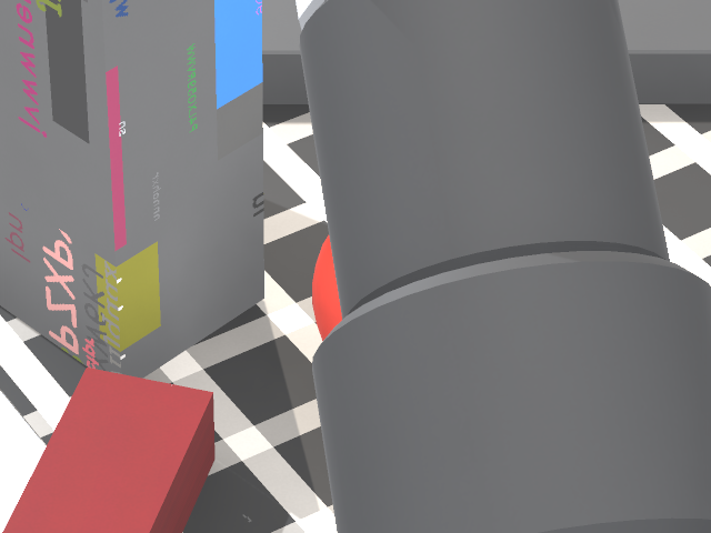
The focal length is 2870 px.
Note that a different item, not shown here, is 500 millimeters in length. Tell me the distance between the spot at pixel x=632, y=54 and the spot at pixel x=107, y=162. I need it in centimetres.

21.9

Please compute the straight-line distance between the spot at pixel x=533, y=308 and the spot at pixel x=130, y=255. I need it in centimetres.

37.5

